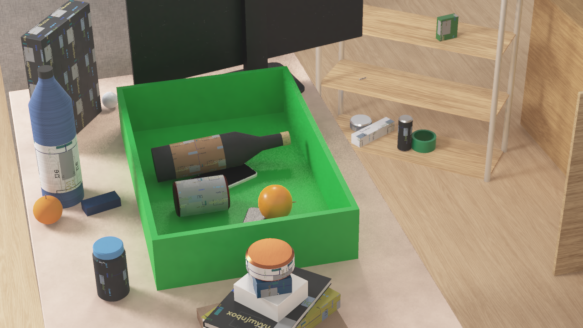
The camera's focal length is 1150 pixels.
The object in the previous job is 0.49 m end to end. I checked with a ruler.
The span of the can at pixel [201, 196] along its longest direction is 0.12 m.
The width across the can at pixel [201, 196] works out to 0.07 m.
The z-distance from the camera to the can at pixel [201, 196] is 2.35 m.
